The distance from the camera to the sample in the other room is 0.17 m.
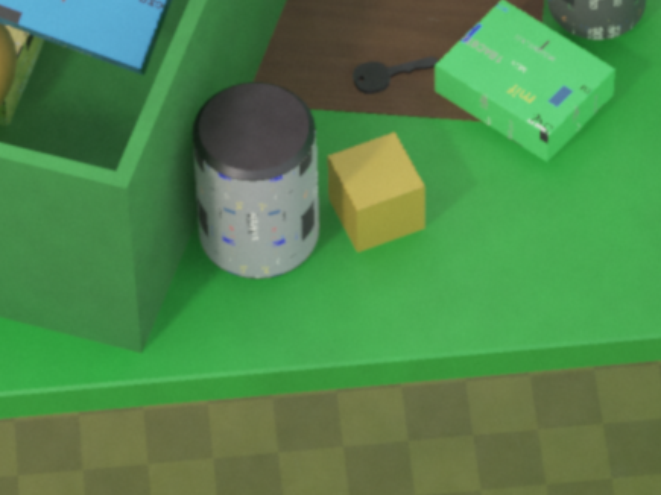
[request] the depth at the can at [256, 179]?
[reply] 2.53 m
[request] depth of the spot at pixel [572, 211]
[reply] 2.65 m
